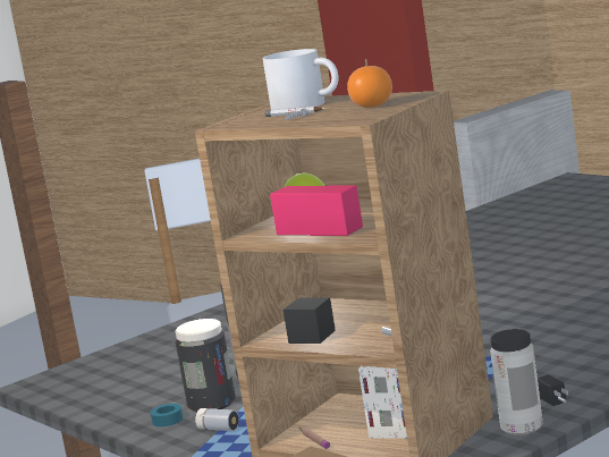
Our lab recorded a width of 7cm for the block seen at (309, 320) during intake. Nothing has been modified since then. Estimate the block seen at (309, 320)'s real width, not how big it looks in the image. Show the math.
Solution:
Actual size ≈ 7.0 cm (your figure)
There's nothing to calculate: the width is 7.0 cm.
